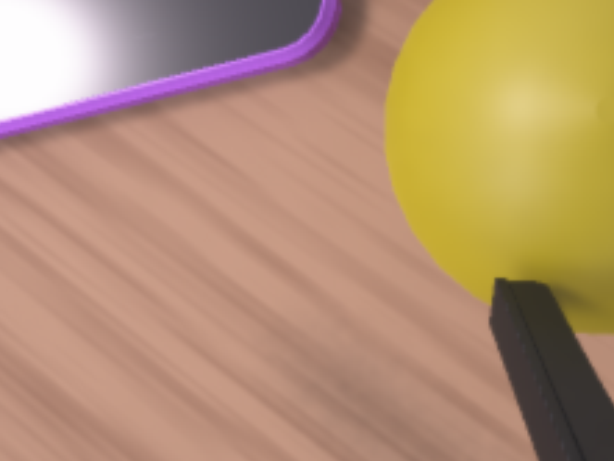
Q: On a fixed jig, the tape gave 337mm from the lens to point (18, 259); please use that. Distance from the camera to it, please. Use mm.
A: 337mm
